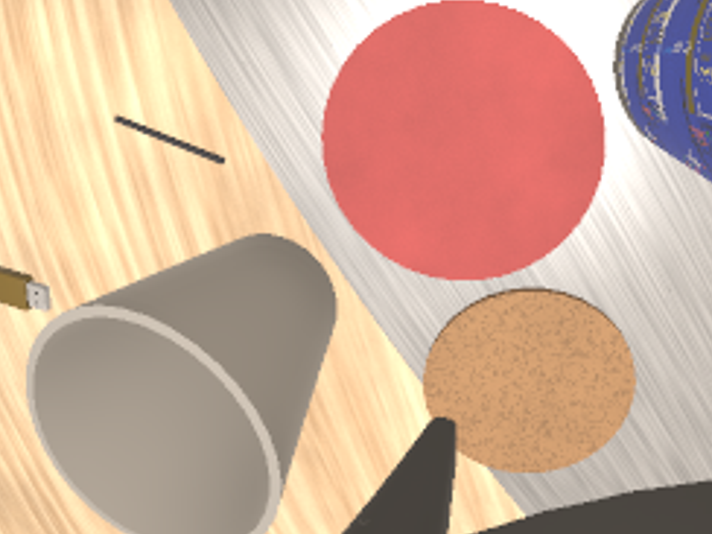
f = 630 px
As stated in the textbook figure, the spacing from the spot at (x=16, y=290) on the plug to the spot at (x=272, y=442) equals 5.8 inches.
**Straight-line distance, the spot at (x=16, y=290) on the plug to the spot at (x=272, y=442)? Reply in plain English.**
5.8 inches

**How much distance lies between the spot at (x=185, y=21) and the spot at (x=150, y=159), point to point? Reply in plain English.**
1.7 inches

